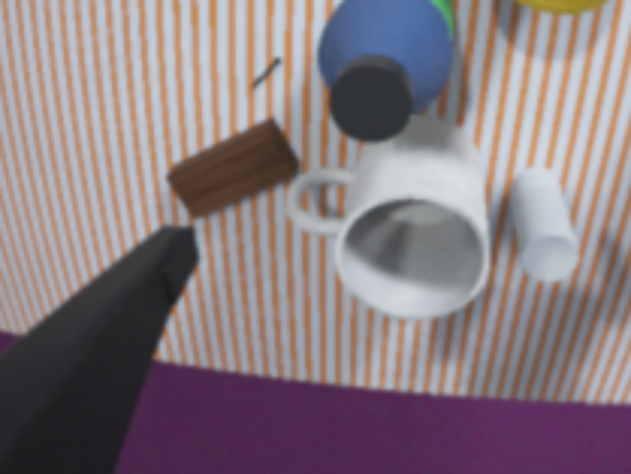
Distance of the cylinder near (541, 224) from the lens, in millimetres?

362 millimeters

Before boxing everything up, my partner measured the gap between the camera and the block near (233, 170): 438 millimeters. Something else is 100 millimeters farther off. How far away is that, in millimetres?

538 millimeters

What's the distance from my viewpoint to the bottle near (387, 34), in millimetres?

243 millimeters

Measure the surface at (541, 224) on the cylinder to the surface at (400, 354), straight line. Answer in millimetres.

206 millimeters

